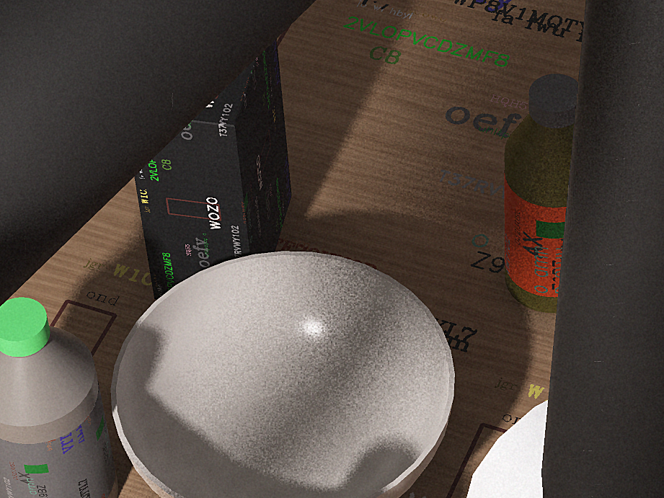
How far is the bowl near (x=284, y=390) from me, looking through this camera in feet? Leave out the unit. 4.9
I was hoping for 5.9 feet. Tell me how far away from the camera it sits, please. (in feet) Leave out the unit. 4.9
